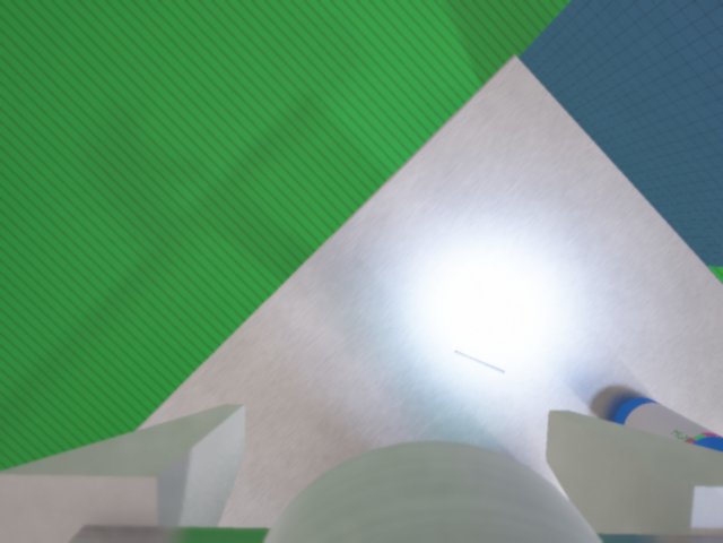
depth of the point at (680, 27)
66.8 centimeters.
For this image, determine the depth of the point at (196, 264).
132.1 centimeters.
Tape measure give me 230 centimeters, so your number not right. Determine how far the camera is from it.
230 centimeters.
